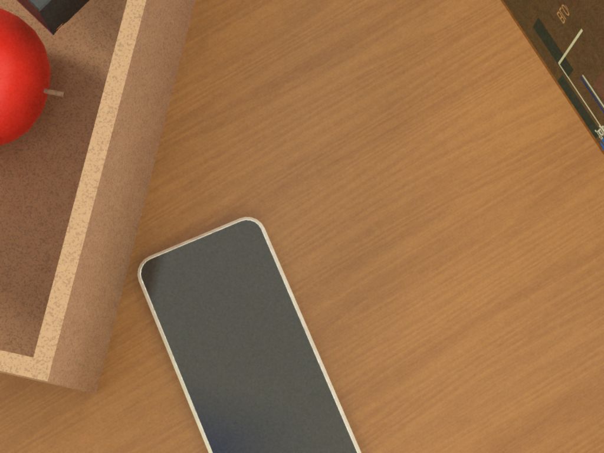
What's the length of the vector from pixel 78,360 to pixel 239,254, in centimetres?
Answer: 11 centimeters
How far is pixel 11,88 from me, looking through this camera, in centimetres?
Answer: 56.6 centimeters
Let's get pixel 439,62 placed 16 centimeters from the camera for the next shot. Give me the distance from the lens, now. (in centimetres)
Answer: 63.5 centimeters
